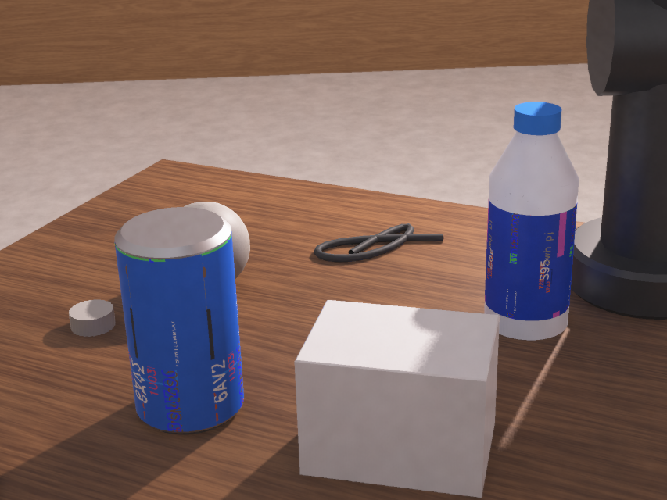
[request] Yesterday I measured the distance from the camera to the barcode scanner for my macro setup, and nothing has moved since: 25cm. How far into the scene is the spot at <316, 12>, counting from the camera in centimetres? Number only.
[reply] 376.1
